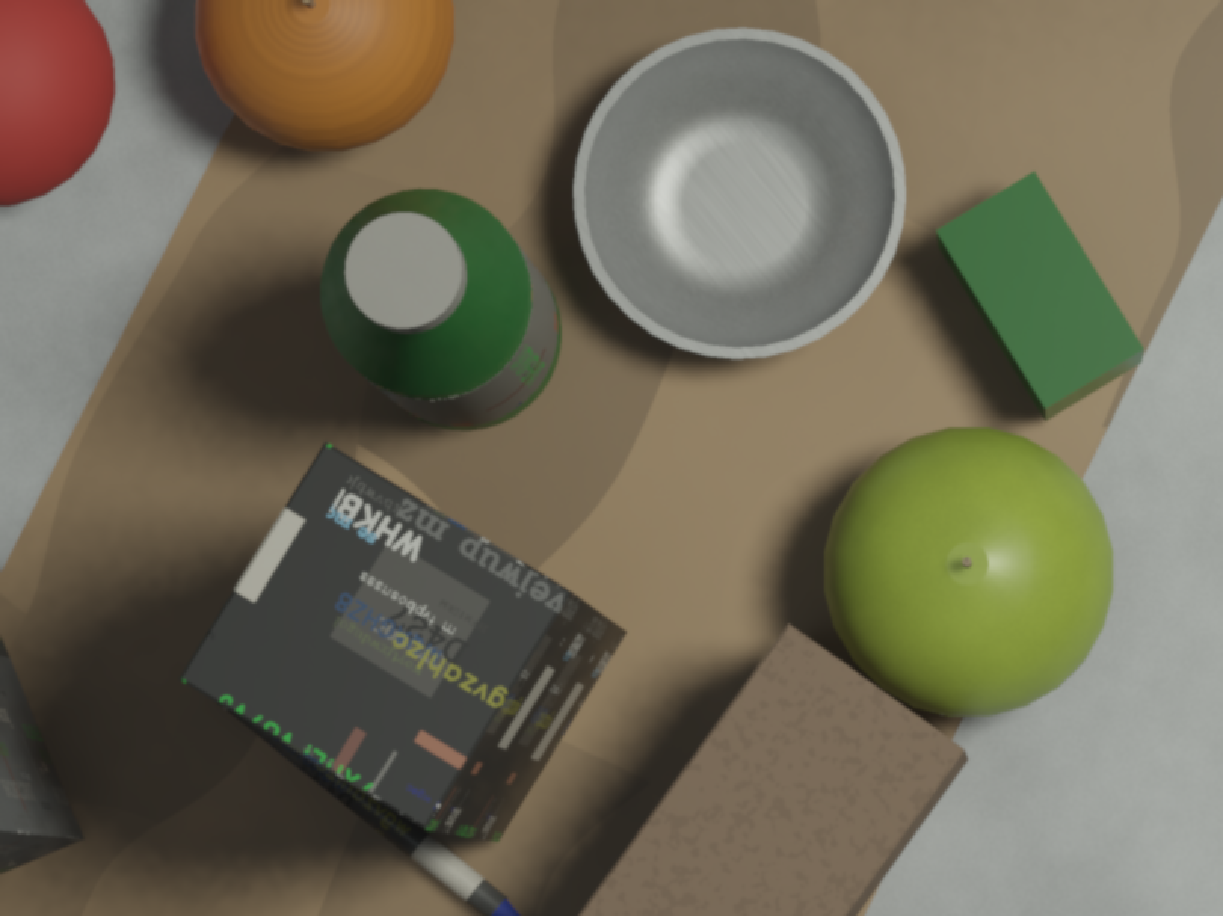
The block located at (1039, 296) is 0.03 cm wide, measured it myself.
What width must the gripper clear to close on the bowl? 0.09 meters
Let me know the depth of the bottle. 1.54 meters
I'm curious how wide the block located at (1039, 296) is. It looks closer to 0.03 meters, so I'd double-check that 0.03 cm.
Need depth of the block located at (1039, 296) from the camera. 1.67 meters
